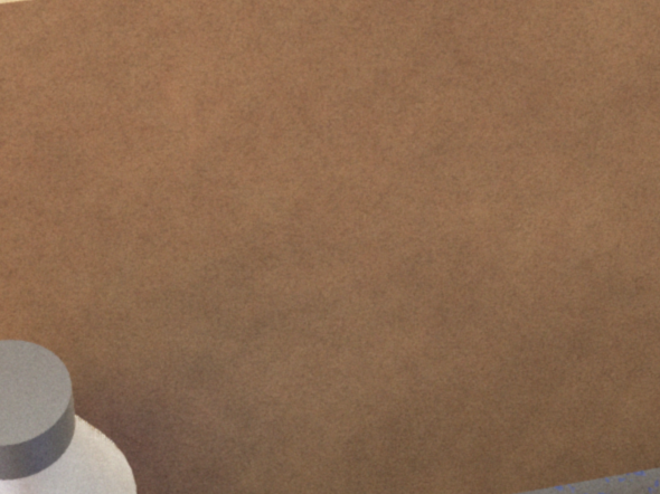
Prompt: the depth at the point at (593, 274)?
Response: 47 centimeters

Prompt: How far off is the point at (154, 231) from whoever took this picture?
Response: 41.6 centimeters

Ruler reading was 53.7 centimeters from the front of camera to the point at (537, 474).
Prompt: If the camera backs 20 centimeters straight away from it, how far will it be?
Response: 73.7 centimeters

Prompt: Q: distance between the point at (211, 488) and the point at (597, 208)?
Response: 14.1 centimeters

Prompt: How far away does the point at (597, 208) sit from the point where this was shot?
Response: 45.1 centimeters

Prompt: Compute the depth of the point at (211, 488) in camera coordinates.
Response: 50.1 centimeters

